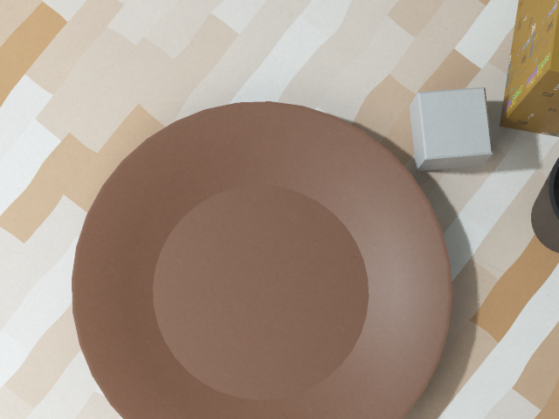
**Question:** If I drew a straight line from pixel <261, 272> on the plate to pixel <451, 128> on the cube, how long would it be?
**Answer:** ~0.16 meters

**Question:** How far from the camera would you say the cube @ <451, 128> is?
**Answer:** ~1.33 meters

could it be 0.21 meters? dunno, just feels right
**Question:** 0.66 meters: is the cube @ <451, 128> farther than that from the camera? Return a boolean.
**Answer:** true

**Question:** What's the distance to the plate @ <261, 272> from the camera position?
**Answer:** ~1.35 meters

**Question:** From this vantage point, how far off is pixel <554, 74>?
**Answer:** ~1.22 meters

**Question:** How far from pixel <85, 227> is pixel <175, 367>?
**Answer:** ~0.11 meters

